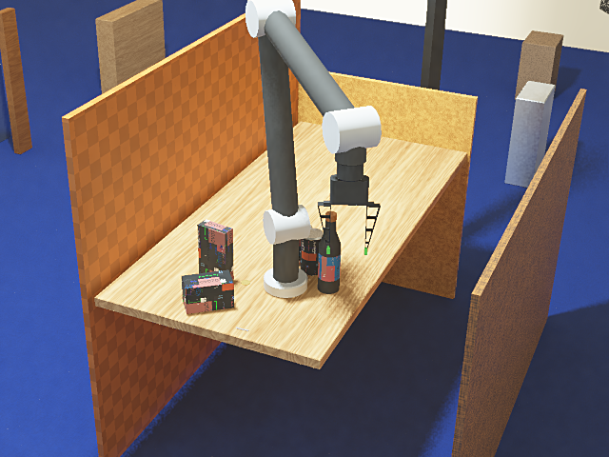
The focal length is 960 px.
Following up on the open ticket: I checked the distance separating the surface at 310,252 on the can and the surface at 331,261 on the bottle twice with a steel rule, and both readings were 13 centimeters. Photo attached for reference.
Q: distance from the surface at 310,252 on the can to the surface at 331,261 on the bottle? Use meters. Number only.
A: 0.13
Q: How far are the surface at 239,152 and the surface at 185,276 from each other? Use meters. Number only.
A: 1.03
